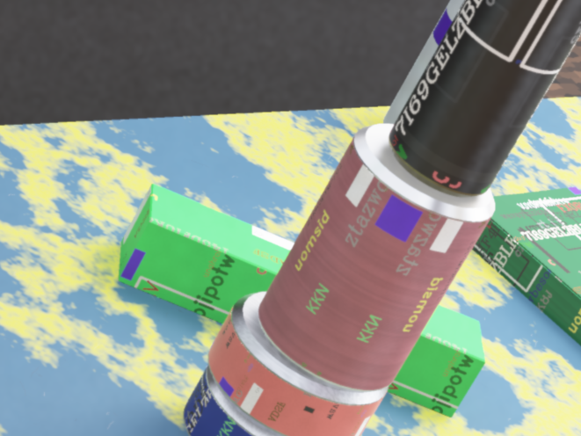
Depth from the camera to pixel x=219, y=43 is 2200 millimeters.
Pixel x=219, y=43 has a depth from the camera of 2200 millimeters.
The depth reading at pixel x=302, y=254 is 1447 millimeters.
